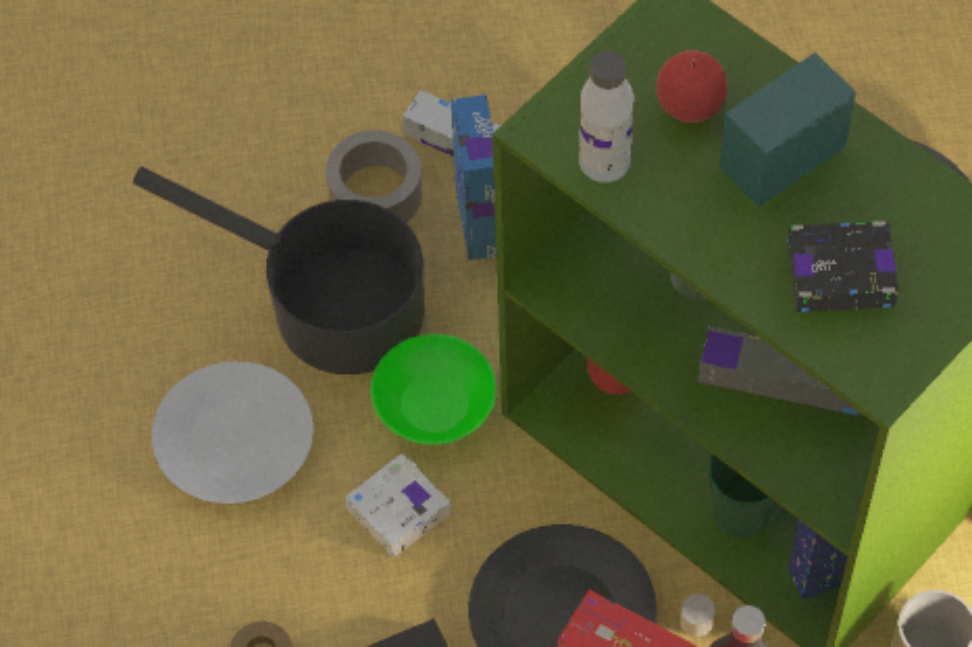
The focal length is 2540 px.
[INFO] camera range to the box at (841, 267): 2.21 m
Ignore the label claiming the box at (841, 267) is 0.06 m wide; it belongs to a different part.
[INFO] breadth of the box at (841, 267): 0.09 m
